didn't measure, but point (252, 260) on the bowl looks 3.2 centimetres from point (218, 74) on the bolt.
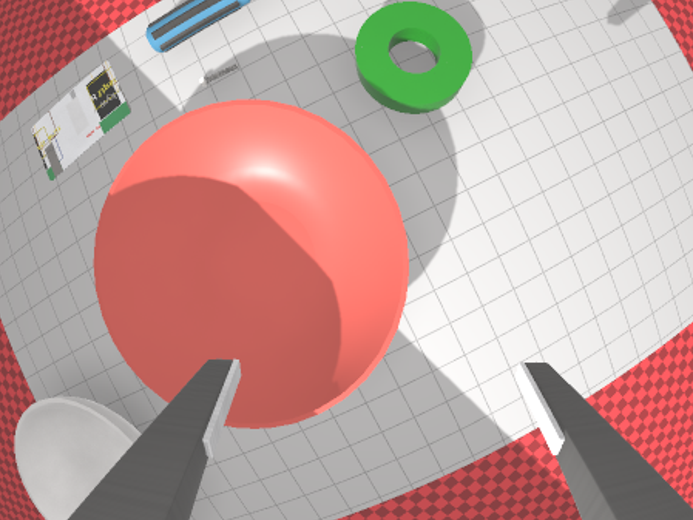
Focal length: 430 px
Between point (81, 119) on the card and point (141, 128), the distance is 5.7 centimetres.
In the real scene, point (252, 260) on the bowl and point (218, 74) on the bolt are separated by 12.4 centimetres, point to point.
